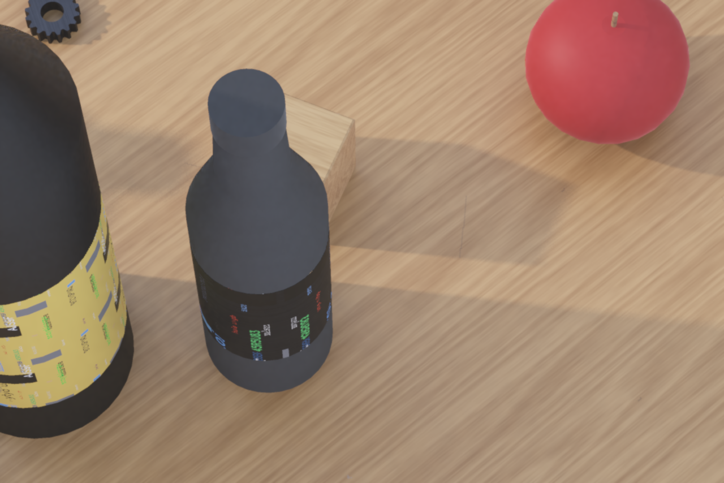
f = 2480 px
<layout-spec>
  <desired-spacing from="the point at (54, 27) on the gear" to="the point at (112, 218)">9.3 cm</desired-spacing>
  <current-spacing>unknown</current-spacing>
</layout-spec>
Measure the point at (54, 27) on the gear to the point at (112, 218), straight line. ~10.6 cm
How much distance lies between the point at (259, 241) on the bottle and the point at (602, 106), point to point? ~21.6 cm
